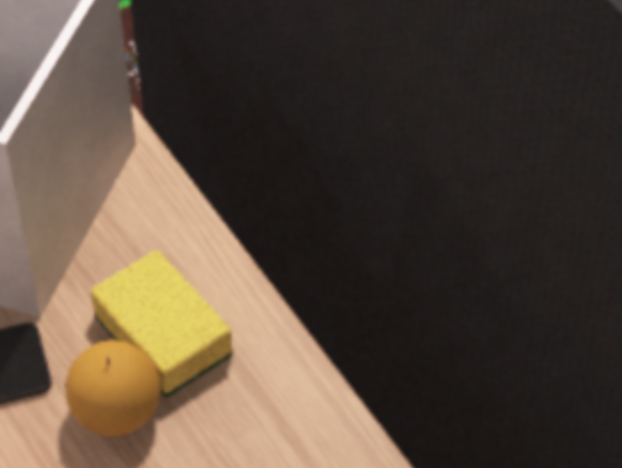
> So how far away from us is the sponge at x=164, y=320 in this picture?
~1.51m
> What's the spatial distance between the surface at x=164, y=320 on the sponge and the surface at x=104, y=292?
~0.06m
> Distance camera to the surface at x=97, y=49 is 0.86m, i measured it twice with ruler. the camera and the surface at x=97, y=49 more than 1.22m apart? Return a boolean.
False
